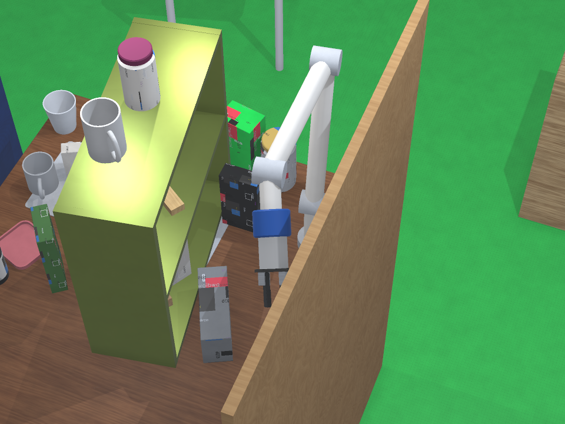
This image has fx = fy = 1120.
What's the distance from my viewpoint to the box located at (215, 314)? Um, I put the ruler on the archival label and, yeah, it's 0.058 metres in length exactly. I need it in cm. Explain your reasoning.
True span ≈ 20.3 cm
Opposite edges: (211, 266), (217, 362)
Span in pixels = √((217 − 211)² + (362 − 266)²) = 96 px
Depth = focal length × true span ÷ span in pixels = 1120 × 20.3 ÷ 96 = 236.8 cm
